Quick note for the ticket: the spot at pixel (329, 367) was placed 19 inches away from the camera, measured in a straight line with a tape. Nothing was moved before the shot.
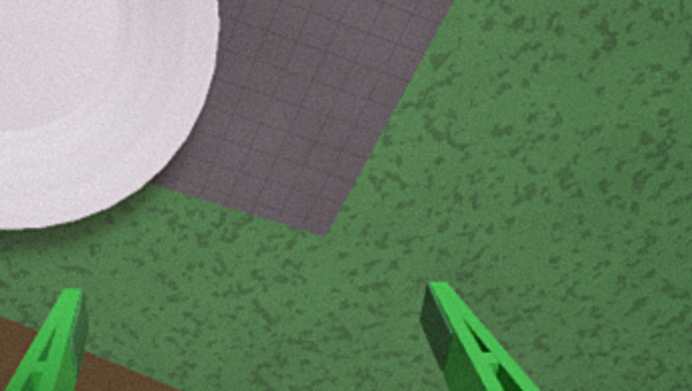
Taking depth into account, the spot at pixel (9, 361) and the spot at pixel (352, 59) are 57 inches apart.
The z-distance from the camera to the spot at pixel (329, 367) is 19 inches.
